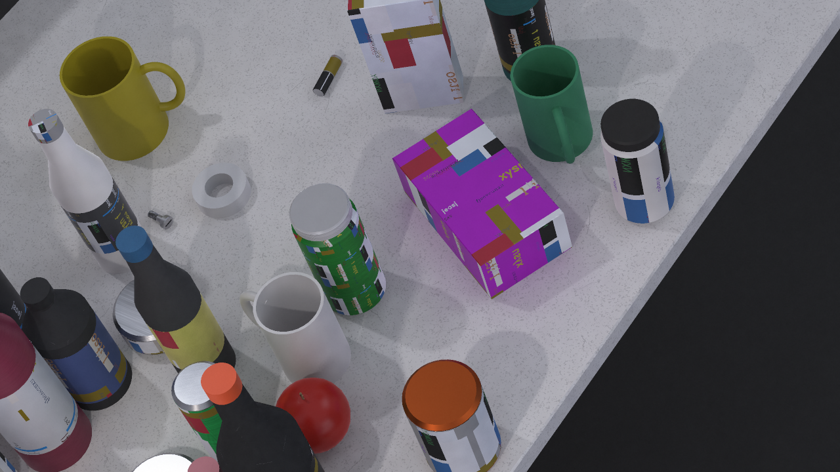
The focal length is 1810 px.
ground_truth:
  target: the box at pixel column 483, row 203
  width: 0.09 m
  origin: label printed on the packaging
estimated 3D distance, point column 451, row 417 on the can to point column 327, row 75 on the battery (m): 0.44
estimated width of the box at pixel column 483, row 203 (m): 0.09
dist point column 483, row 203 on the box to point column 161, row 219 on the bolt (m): 0.3
